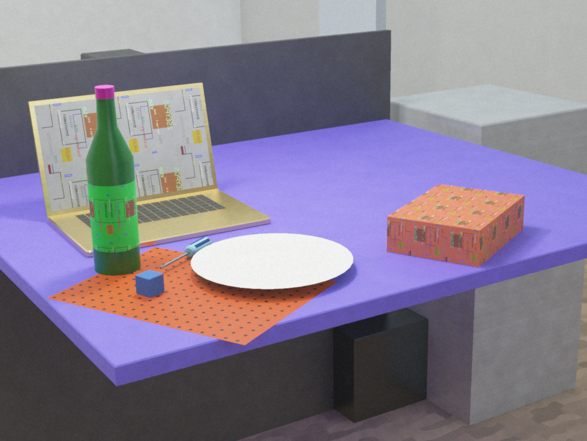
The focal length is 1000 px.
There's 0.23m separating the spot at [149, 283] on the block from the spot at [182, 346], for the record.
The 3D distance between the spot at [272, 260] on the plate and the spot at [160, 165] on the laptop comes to 0.54m.
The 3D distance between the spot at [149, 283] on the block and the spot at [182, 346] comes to 0.23m.
